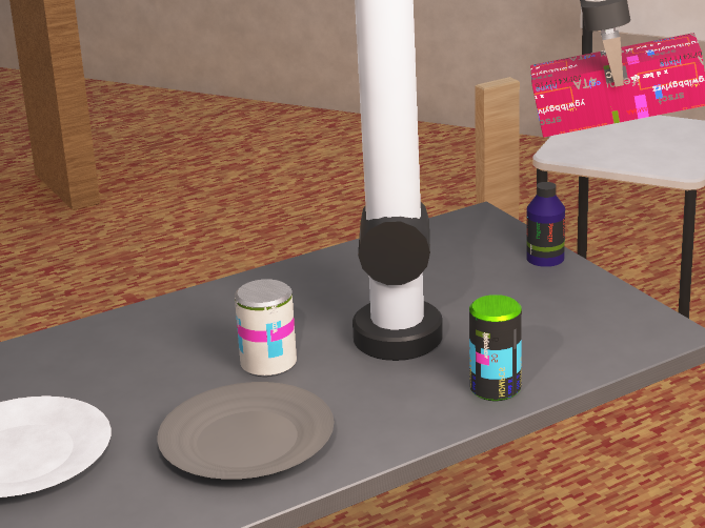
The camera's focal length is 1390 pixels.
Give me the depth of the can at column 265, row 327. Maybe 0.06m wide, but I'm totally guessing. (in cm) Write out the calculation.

Physical size ≈ 7.1 cm
Opposite edges: (237, 329), (293, 325)
Size in the image = √((293 − 237)² + (329 − 325)²) = 56 px
Distance from the camera = focal length × physical size / size in the image = 1390 × 7.1 / 56 = 176.2 cm
